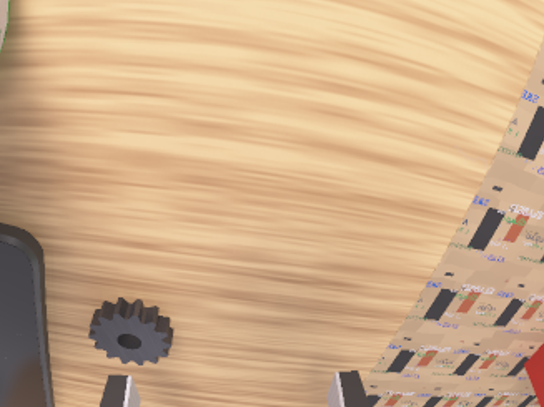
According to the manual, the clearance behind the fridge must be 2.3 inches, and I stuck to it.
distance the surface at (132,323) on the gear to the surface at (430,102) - 4.6 inches.
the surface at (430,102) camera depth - 4.1 inches.
